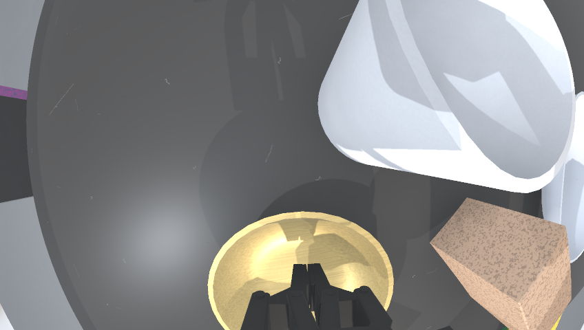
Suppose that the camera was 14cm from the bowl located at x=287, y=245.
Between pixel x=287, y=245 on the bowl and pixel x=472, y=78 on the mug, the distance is 14cm.
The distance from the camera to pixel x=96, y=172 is 14cm.
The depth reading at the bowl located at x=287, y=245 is 14cm.
